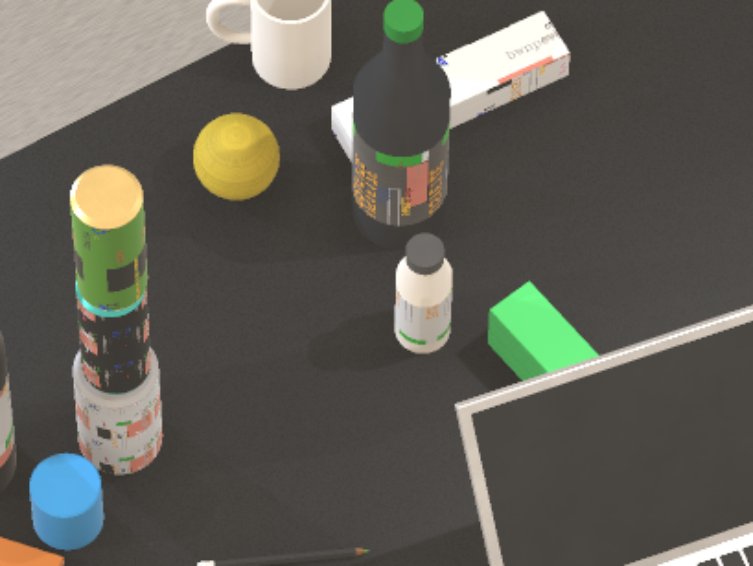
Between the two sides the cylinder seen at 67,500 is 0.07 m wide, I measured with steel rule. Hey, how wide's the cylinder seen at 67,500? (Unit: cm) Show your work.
Real size = 7.0 cm (from the question)
So the width is 7.0 cm.
